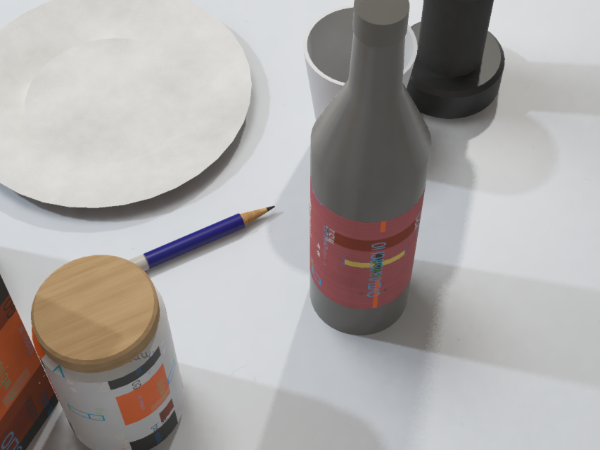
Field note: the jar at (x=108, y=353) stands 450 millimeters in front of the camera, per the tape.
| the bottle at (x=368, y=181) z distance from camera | 457 millimeters |
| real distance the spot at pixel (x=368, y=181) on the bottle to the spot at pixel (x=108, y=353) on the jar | 135 millimeters |
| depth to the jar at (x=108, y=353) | 450 millimeters |
